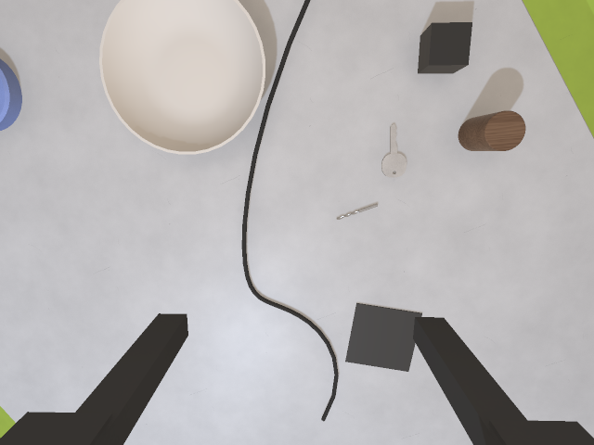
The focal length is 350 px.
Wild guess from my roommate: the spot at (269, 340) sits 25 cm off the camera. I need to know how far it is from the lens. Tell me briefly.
In camera coordinates, the spot at (269, 340) has a depth of 45.5 cm.

